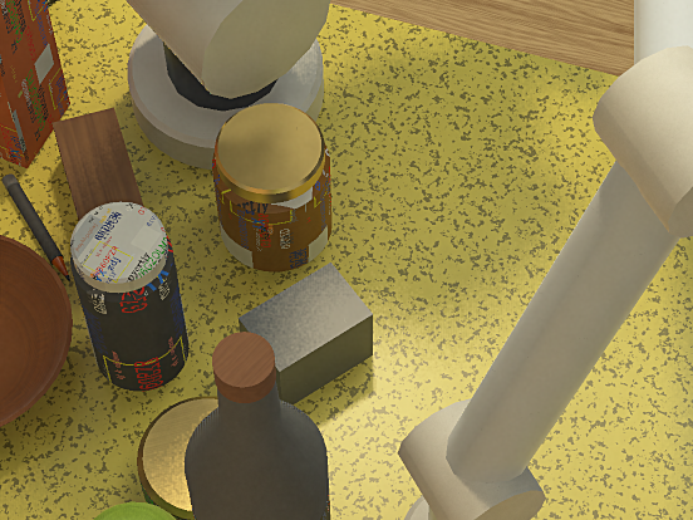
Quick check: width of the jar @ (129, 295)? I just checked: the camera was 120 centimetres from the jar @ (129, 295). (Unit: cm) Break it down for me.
Distance = 120.0 cm (as stated)
Opposite edges: (82, 308), (178, 284)
Span in the image = √((178 − 82)² + (308 − 284)²) = 99 px
Focal length ≈ 1920 px
Physical span = distance × span in the image ÷ focal length = 120.0 × 99 ÷ 1920 = 6.2 cm
